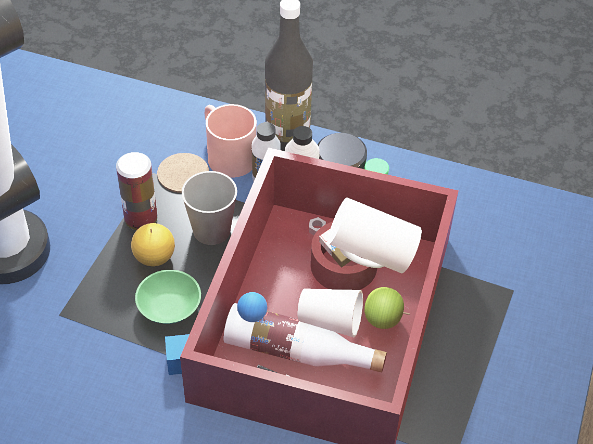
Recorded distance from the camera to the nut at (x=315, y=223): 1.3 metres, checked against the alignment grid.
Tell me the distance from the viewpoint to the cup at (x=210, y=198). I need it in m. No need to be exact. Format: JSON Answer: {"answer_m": 1.3}
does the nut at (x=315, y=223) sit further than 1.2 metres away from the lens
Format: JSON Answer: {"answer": true}
